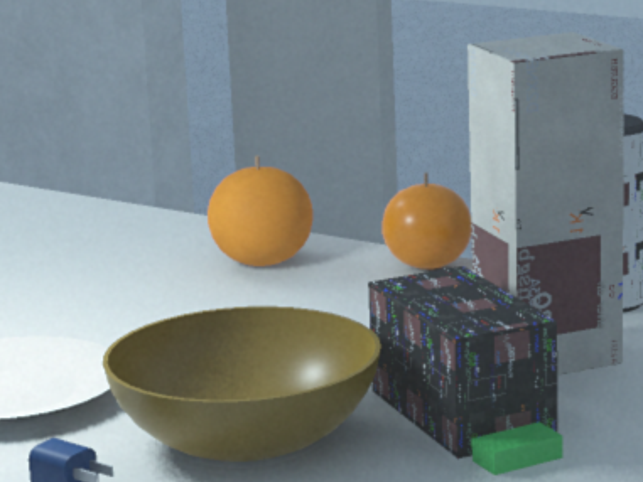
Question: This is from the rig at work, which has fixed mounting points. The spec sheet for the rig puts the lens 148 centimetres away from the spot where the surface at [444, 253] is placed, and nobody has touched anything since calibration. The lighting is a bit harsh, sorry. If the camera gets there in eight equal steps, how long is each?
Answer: 18.5 centimetres

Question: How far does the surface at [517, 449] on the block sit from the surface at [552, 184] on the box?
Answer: about 19 centimetres

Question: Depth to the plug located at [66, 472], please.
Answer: about 110.6 centimetres

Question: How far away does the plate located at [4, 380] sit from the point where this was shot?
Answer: about 130.4 centimetres

